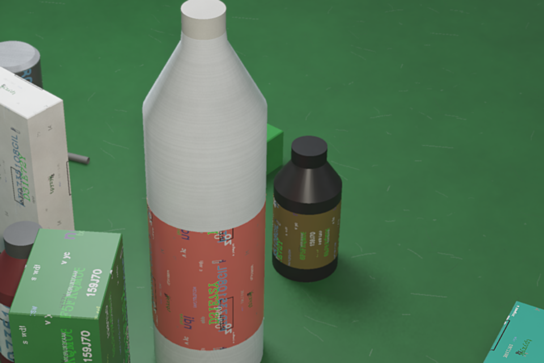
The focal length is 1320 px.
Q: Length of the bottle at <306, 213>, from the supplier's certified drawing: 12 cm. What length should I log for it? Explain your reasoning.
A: Actual size = 12.0 cm (as stated)
There's nothing to calculate: the length is 12.0 cm.
